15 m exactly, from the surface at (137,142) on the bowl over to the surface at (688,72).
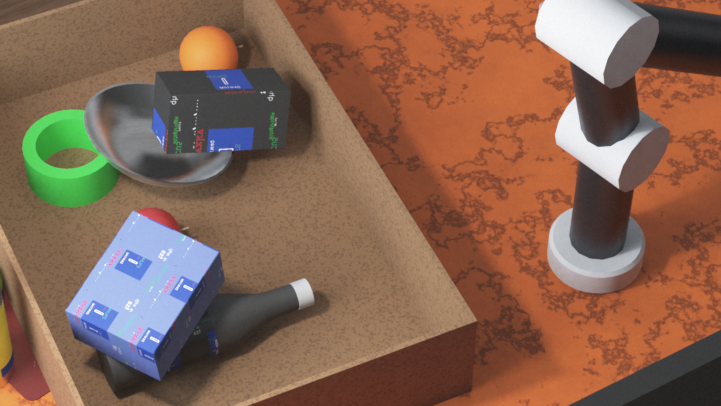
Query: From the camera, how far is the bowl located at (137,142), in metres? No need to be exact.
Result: ~2.4 m
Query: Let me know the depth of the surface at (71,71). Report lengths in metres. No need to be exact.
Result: ~2.5 m
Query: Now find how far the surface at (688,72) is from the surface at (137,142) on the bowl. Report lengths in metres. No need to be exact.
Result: Roughly 0.6 m. The 15 m figure must have the wrong number or unit.
